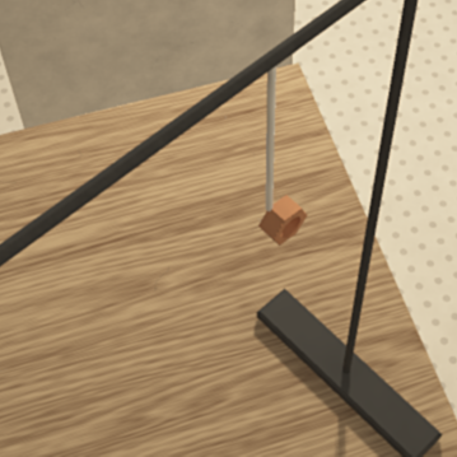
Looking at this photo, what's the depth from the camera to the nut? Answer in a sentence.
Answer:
The camera is 45.5 cm from the nut.
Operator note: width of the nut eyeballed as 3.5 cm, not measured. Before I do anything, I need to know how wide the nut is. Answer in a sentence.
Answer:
It's about 1.9 cm across.
